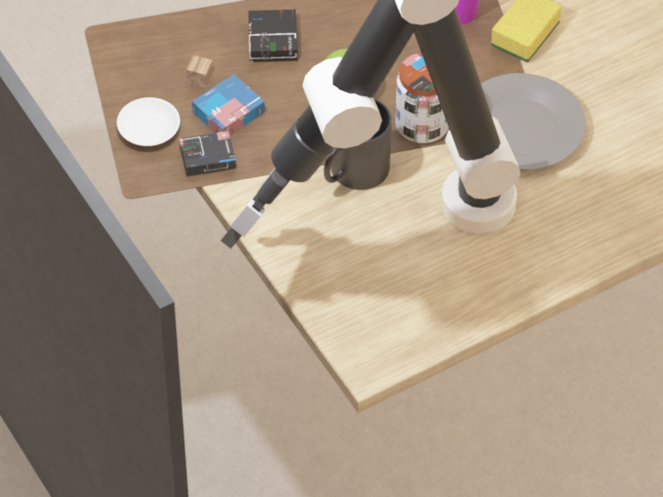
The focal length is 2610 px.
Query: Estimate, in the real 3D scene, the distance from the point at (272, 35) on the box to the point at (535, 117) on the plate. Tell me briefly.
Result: Around 42cm, point to point.
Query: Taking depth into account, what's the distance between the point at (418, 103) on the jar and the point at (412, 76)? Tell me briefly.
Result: 4cm
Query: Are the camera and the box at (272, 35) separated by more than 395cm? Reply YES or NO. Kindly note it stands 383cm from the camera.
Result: NO
